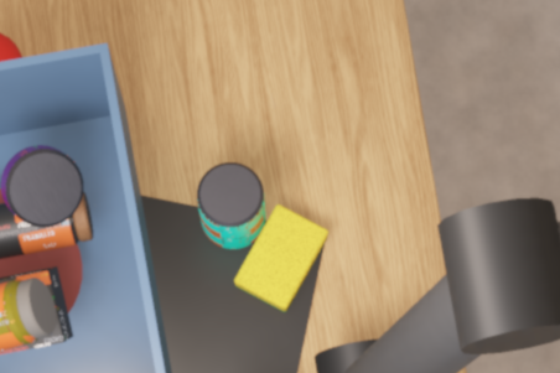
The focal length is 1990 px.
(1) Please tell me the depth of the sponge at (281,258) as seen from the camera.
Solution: Relative to the camera, the sponge at (281,258) sits at a depth of 2.25 m.
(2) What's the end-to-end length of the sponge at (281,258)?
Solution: The span of the sponge at (281,258) along its longest direction is 0.1 m.
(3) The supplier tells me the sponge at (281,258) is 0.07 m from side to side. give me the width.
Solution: The span of the sponge at (281,258) from edge to edge is 0.07 m.
